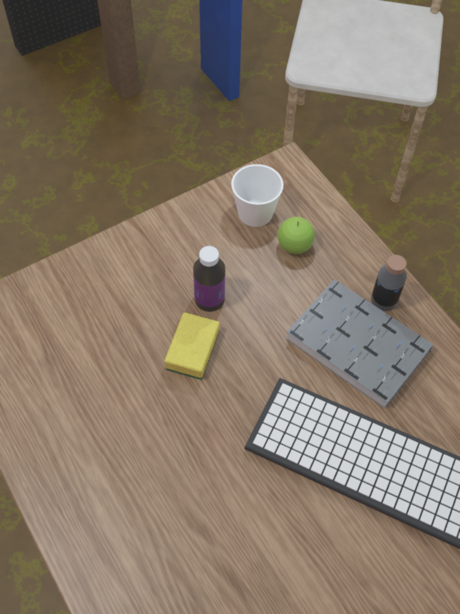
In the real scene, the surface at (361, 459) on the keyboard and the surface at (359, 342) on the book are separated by 197 millimeters, point to point.
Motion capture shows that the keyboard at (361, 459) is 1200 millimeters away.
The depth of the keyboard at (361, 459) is 1200 millimeters.
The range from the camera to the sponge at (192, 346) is 1282 millimeters.
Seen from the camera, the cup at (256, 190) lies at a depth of 1463 millimeters.
